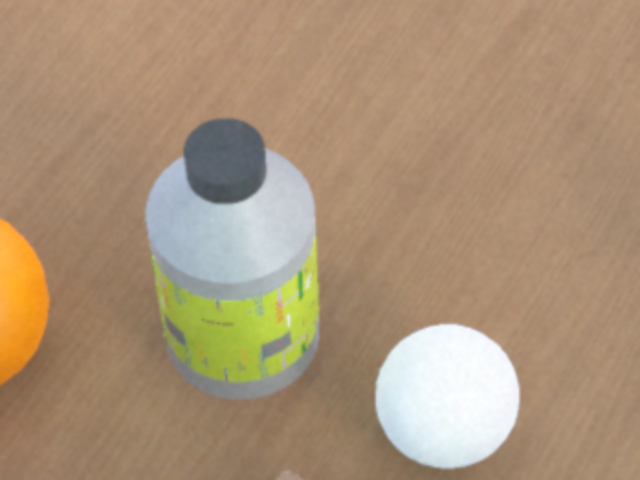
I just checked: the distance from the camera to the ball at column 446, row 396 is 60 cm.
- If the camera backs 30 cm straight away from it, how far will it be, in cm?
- 90 cm.
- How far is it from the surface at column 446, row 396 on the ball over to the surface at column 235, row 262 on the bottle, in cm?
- 7.1 cm.
